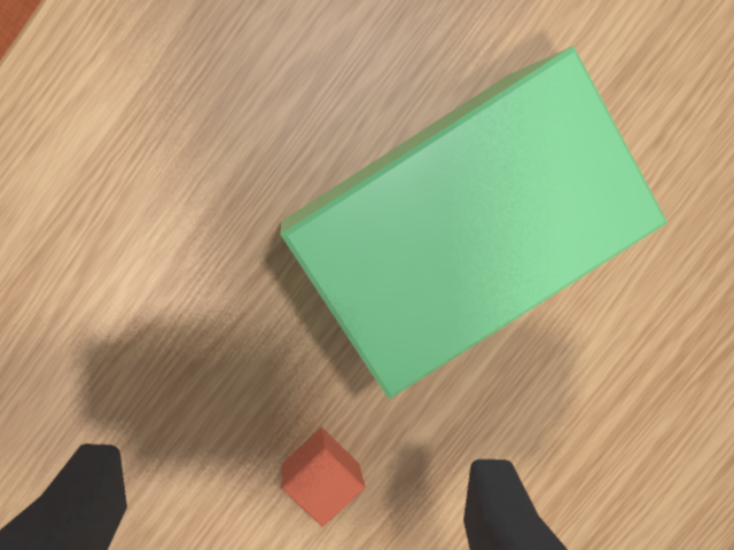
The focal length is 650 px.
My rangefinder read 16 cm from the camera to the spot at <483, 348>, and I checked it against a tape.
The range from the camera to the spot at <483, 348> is 16 cm.
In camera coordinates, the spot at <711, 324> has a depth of 16.6 cm.
